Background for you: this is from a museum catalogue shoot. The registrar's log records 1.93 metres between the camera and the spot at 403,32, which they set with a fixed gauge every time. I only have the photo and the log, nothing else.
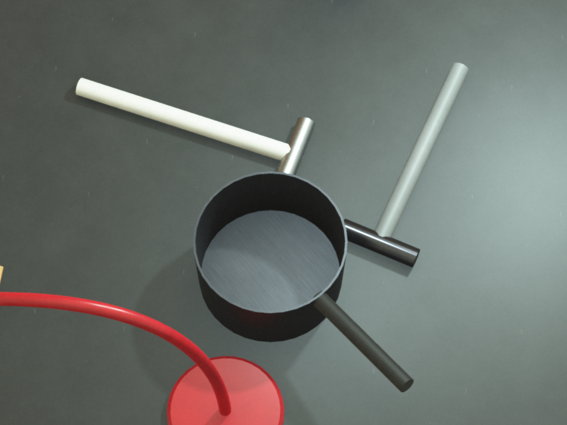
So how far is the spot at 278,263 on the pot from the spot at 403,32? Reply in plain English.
Straight line: 0.31 metres.
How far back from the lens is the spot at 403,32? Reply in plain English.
The answer is 1.93 metres.
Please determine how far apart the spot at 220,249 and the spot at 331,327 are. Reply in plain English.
I get 0.14 metres.
